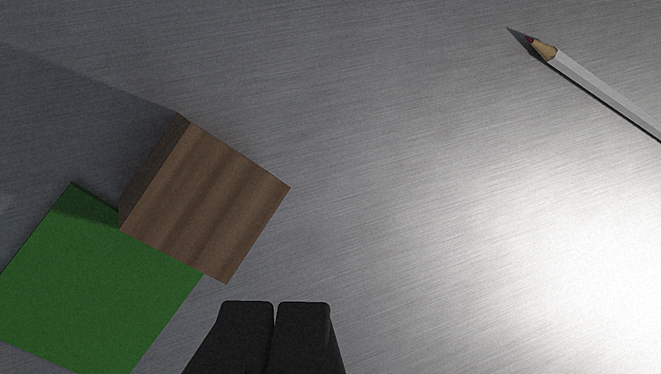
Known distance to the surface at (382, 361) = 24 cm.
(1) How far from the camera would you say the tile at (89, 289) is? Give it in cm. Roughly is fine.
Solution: 18 cm
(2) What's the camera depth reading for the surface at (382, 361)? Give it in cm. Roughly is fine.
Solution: 24 cm
